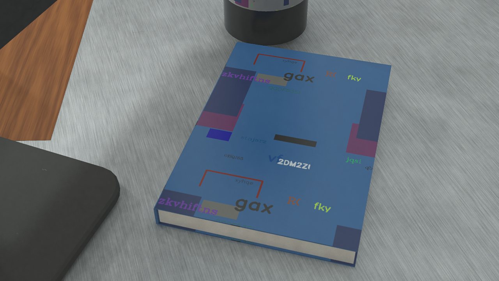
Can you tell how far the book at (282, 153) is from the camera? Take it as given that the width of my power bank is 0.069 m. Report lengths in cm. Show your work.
True size ≈ 14.8 cm
Opposite edges: (192, 131), (373, 166)
Size in pixels = √((373 - 192)² + (166 - 131)²) = 184 px
Focal length ≈ 620 px
Distance = focal length × true size / size in pixels = 620 × 14.8 / 184 = 49.9 cm
